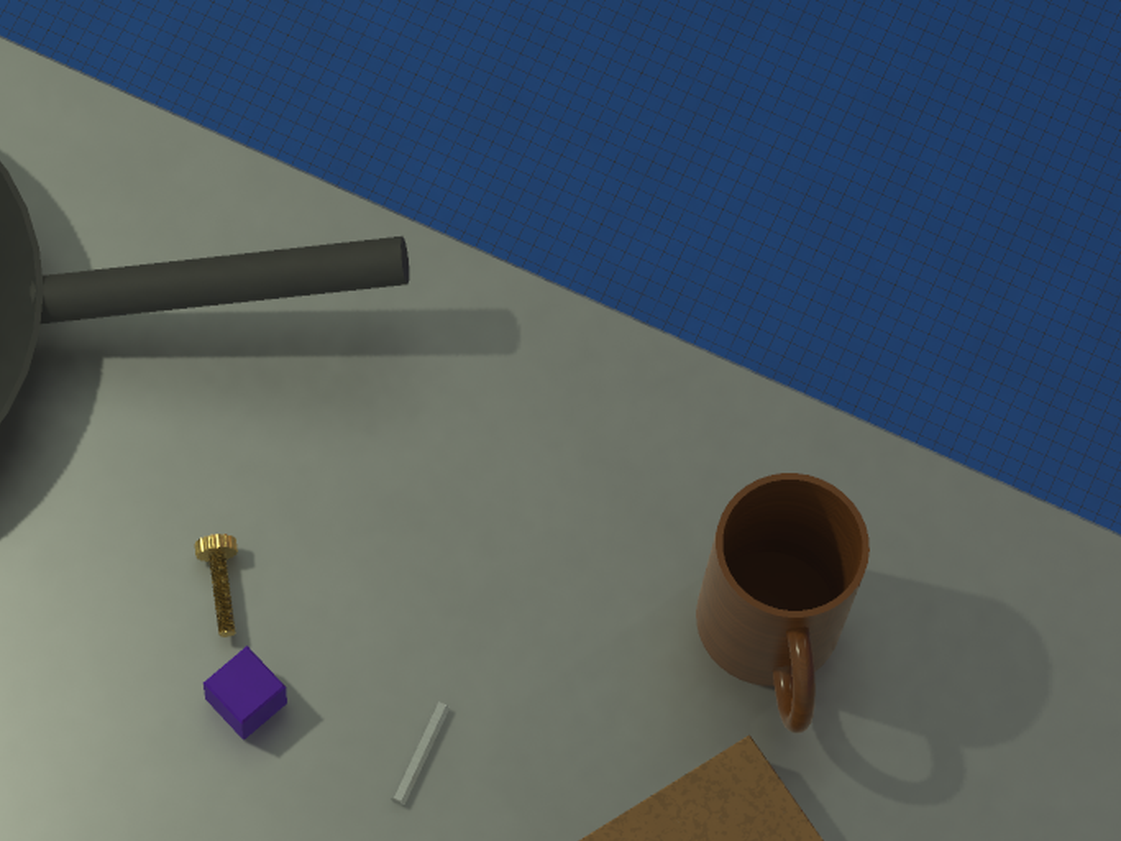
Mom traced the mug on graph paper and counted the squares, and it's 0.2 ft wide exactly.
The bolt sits 5.1 ft from the camera.
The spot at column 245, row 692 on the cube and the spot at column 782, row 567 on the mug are 0.8 ft apart.
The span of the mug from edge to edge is 0.2 ft.
